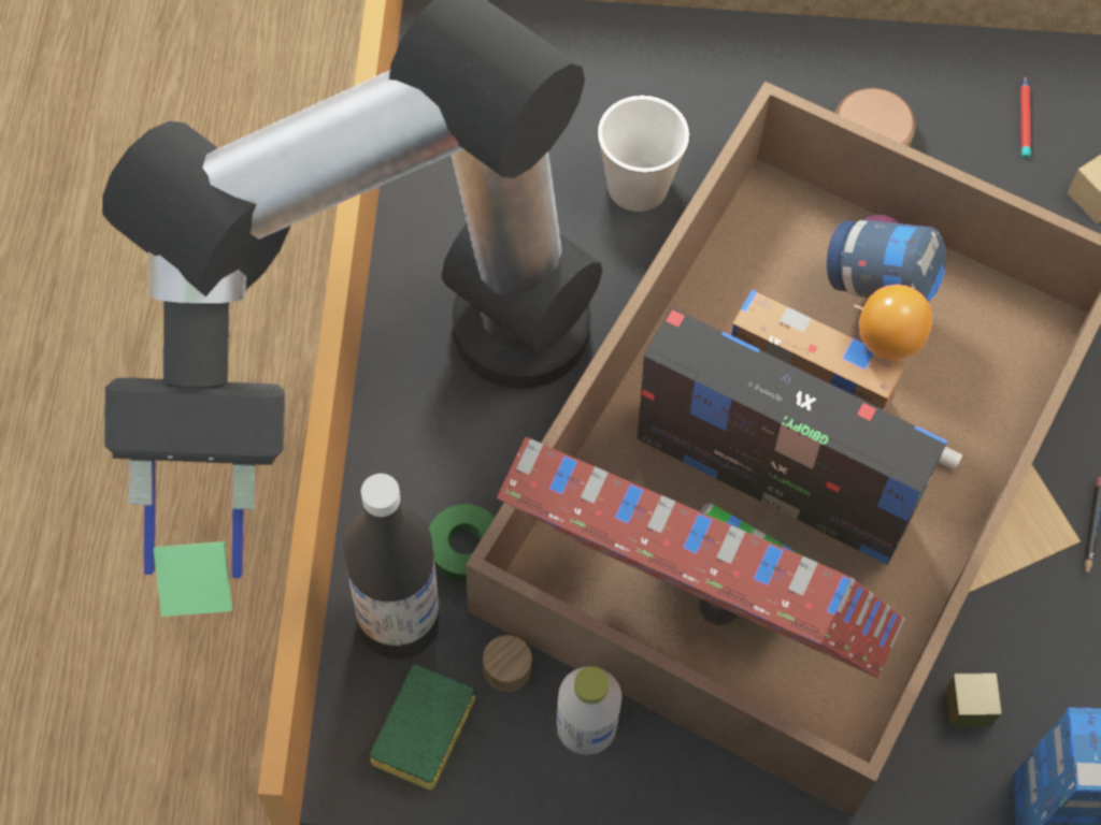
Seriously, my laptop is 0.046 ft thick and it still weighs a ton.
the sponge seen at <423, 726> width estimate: 0.2 ft
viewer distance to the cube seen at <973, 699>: 5.8 ft
